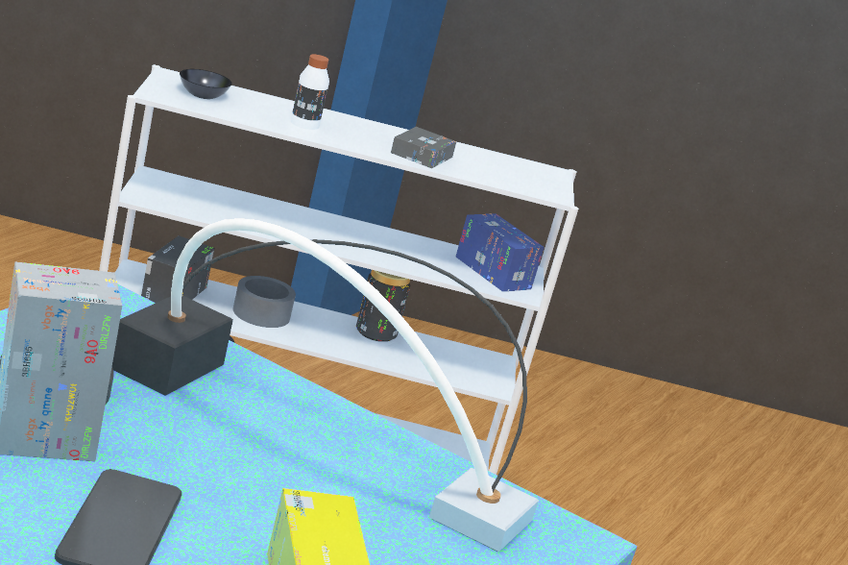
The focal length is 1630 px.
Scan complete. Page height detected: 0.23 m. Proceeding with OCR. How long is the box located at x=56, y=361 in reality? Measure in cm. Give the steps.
Distance from the camera ≈ 150.0 cm
Opposite edges: (44, 457), (70, 268)
Size in pixels = √((70 - 44)² + (457 - 268)²) = 191 px
Actual size = distance from the camera · size in pixels / focal length = 150.0 · 191 / 1630 = 17.6 cm
